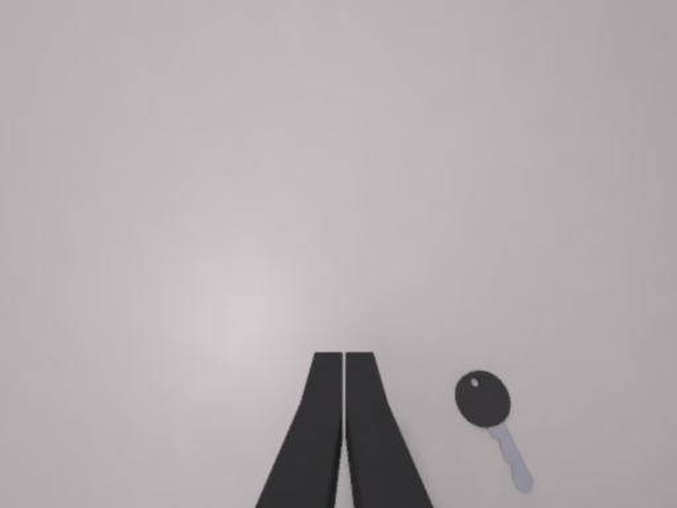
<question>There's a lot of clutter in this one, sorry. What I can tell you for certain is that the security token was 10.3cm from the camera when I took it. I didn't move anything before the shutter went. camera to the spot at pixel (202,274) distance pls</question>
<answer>I'd estimate 20.9cm.</answer>
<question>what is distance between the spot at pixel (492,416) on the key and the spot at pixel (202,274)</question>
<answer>16.1cm</answer>
